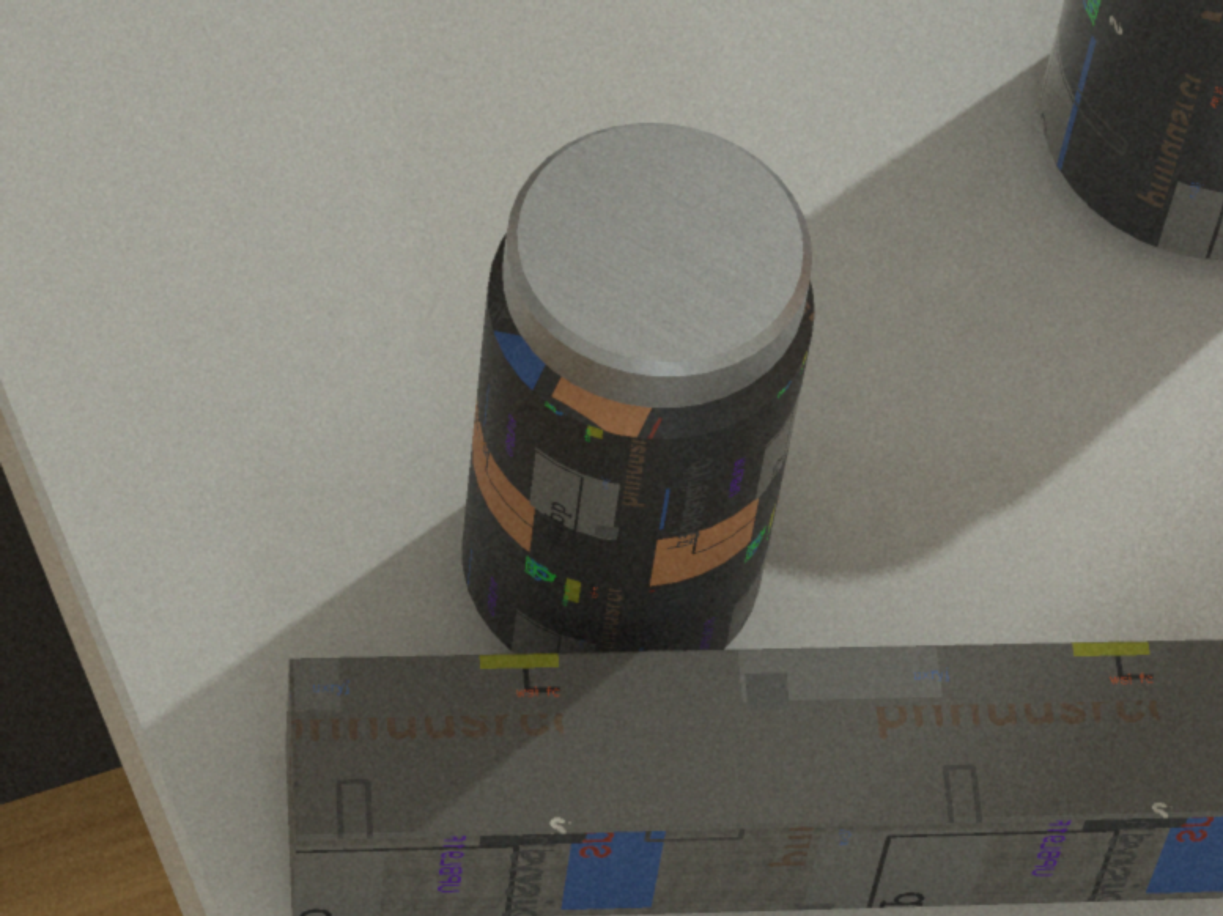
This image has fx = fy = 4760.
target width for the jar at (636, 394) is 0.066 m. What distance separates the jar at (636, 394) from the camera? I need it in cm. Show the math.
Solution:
True span ≈ 6.3 cm
Endpoints: (478, 376), (794, 408)
Span in pixels = sqrt((794 - 478)^2 + (408 - 376)^2) = 318 px
Depth = focal length * true span / span in pixels = 4760 * 6.3 / 318 = 94.3 cm
